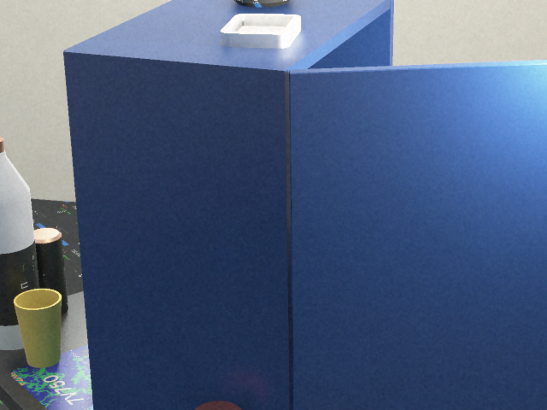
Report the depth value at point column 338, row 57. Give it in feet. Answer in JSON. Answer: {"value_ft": 5}
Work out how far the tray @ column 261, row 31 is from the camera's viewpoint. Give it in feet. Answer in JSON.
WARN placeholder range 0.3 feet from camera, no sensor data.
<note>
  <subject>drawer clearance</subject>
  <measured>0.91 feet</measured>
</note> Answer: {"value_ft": 4.3}
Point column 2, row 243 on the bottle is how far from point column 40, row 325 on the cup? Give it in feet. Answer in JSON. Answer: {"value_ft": 0.4}
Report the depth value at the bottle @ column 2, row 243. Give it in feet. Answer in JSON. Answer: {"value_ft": 5.5}
